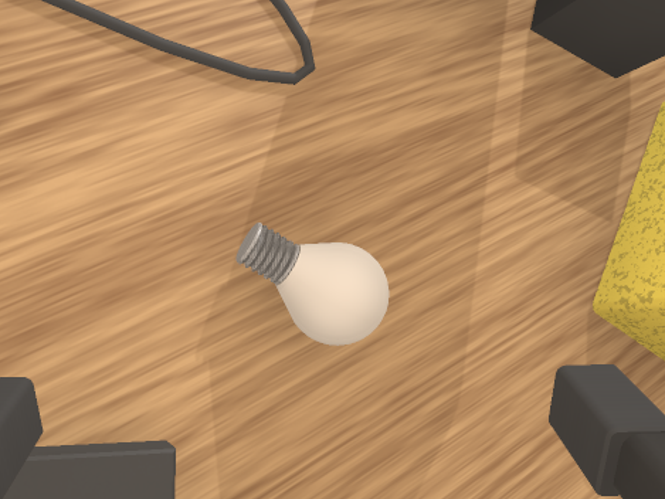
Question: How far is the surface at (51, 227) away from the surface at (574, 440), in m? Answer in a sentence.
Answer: The distance is about 0.122 meters.

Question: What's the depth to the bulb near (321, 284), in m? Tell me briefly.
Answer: Somewhere near 0.149 meters.

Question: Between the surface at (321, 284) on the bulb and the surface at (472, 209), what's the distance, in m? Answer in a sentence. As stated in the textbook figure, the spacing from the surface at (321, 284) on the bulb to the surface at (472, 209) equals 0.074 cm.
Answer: It looks closer to 0.074 meters, so I'd double-check that 0.074 cm.

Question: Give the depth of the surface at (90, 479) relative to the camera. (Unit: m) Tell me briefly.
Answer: Somewhere near 0.128 meters.

